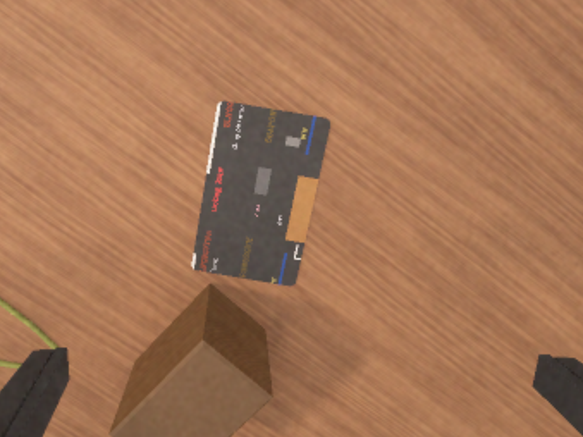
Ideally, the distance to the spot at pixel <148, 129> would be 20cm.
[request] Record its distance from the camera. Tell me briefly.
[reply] 24cm or so.
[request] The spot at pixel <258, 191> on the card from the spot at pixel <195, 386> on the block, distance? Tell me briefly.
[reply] Roughly 10cm in a straight line.
